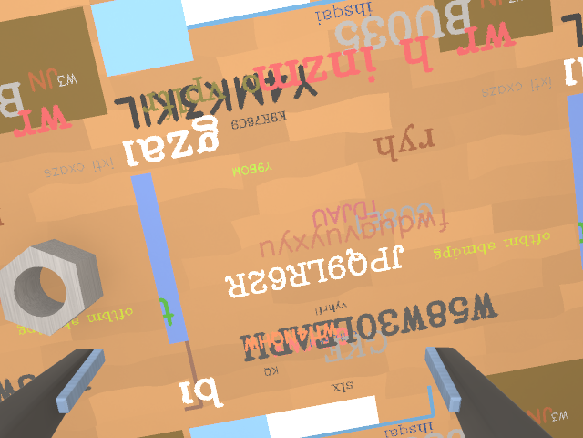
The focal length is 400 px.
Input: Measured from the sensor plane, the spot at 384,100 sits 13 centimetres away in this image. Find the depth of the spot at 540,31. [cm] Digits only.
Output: 12.8
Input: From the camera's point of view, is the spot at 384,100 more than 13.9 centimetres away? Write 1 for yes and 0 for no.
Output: 0
